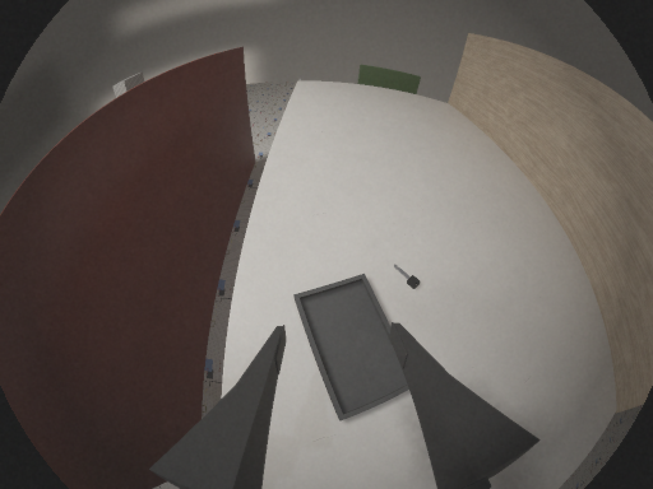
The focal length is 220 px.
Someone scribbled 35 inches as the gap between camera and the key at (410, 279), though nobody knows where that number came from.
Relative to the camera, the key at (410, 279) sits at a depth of 13 inches.
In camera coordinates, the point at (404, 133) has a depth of 27 inches.
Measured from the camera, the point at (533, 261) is 15 inches away.
